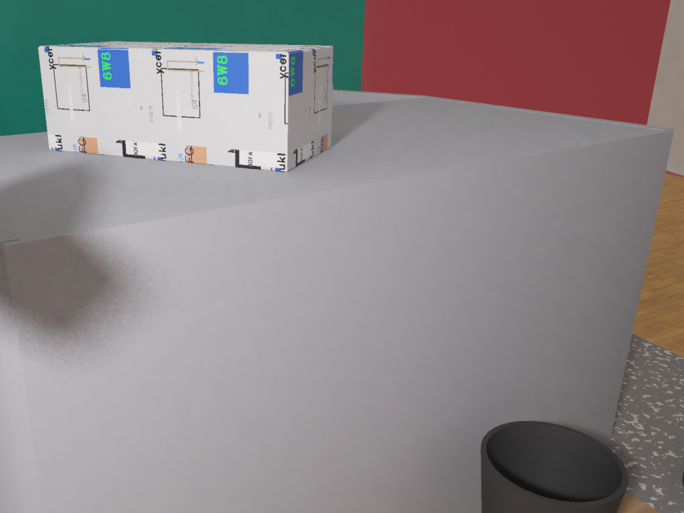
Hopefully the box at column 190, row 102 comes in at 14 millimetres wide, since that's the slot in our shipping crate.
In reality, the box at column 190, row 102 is 60 millimetres wide.
